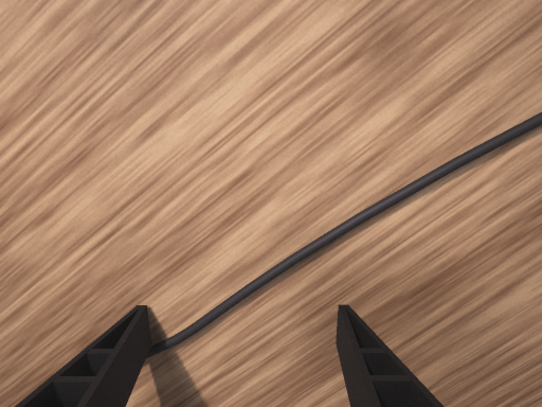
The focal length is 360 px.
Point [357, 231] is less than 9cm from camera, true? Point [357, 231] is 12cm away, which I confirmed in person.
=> No
